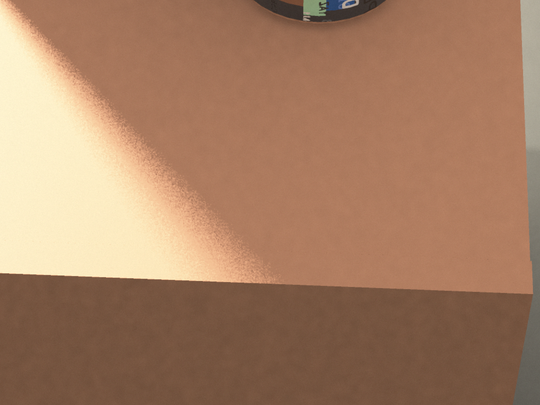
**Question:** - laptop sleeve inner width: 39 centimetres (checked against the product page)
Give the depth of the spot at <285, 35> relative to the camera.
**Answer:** roughly 72.9 centimetres

